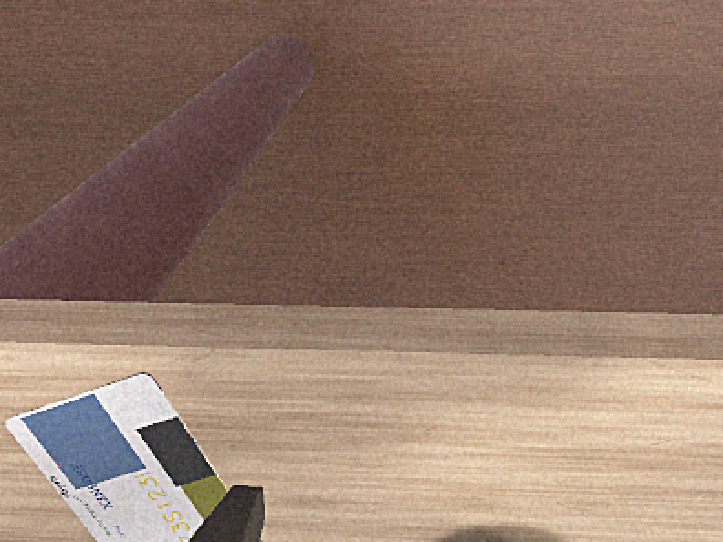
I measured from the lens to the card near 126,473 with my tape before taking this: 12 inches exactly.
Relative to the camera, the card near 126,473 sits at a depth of 12 inches.
